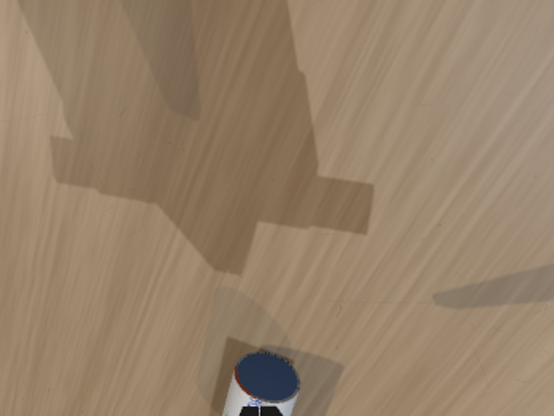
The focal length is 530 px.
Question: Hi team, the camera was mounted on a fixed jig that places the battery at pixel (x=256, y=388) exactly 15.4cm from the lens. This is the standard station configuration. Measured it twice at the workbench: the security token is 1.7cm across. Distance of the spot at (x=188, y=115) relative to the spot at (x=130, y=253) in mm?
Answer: 51 mm

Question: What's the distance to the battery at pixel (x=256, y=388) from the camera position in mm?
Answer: 154 mm

